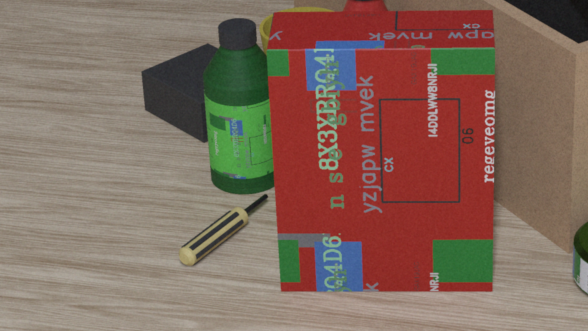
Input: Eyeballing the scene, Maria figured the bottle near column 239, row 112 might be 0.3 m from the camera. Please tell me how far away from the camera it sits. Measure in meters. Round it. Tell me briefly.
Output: It's about 1.4 m away.
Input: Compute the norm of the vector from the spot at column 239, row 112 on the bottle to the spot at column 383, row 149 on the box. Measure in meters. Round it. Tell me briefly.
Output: About 0.2 m, straight-line.
